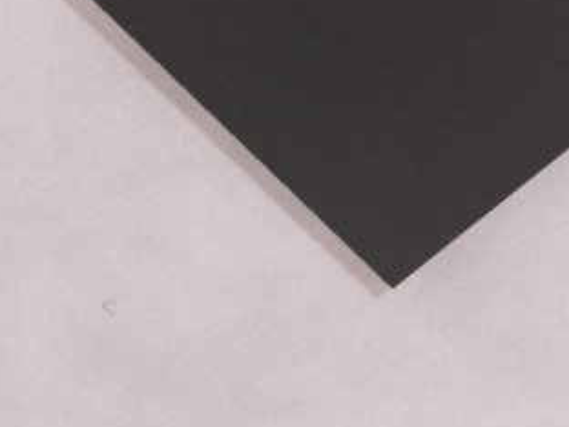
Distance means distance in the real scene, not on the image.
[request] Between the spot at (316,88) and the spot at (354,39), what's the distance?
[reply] Approx. 10 mm
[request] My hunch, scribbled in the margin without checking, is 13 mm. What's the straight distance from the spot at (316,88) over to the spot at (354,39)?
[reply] Approx. 10 mm
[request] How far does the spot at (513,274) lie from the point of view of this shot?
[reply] Approx. 175 mm
